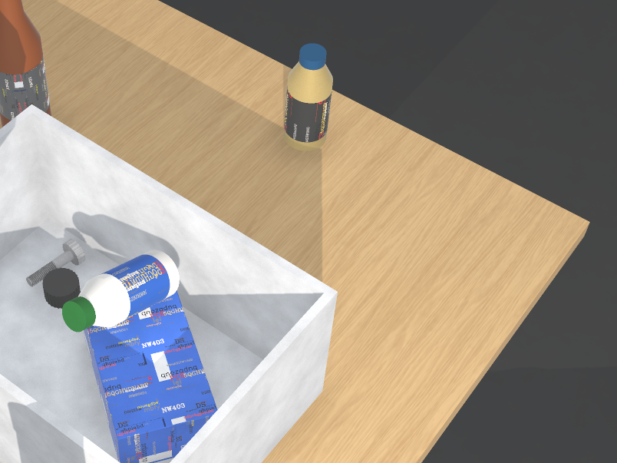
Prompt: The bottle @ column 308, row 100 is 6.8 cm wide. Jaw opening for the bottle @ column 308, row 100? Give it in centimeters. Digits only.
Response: 6.8

